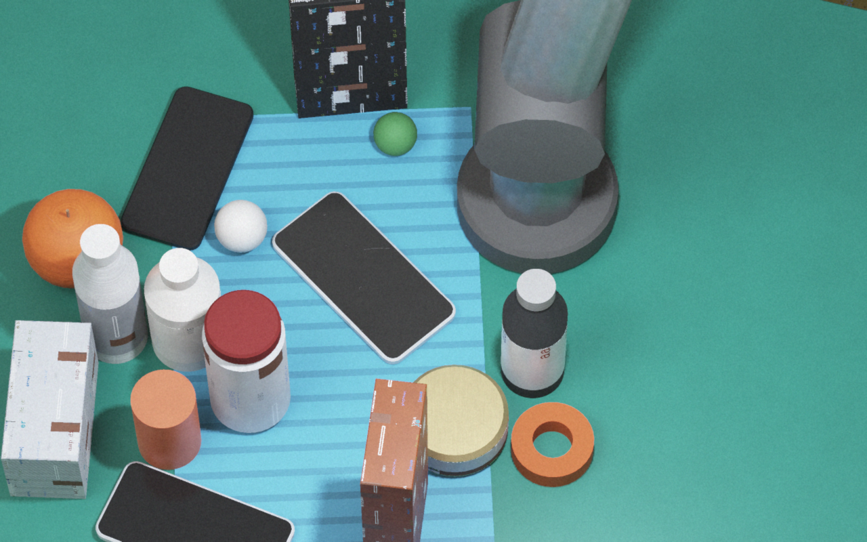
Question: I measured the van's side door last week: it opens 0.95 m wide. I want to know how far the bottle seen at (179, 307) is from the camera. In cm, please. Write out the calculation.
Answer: Physical size ≈ 4.8 cm
Edges: (145, 302), (205, 314)
Apparent size = √((205 − 145)² + (314 − 302)²) = 61 px
Focal length ≈ 3730 px
Depth = focal length × physical size / apparent size = 3730 × 4.8 / 61 = 293.5 cm
